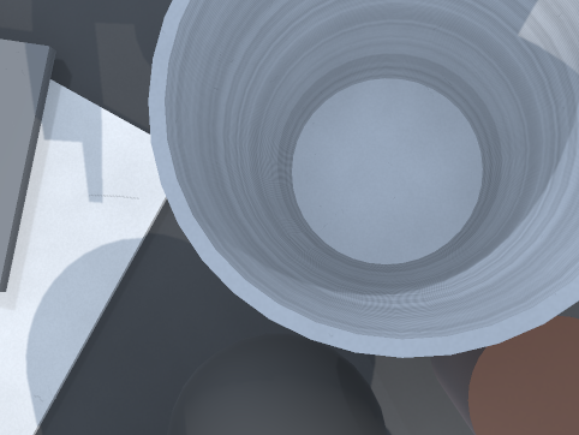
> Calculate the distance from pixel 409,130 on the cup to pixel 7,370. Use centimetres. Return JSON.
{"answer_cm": 14.7}
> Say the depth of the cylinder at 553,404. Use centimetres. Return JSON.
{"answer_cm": 11.8}
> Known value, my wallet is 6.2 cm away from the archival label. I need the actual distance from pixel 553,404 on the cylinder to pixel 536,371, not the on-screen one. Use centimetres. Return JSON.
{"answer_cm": 0.6}
